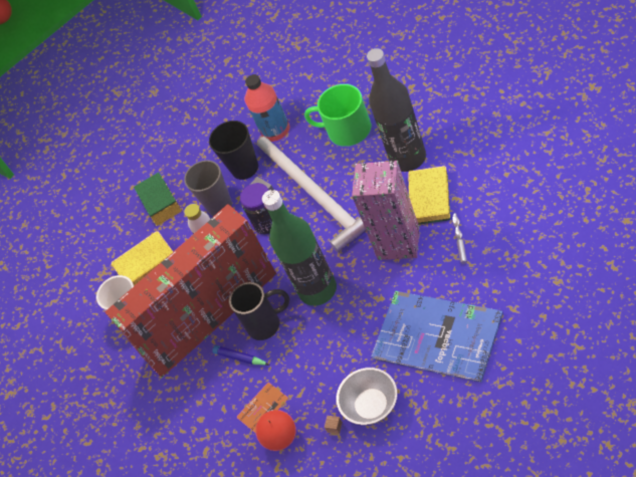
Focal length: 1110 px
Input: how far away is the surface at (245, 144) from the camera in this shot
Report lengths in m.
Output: 2.22 metres
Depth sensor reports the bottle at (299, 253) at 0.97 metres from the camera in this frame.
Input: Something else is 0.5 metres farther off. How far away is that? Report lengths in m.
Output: 1.47 metres
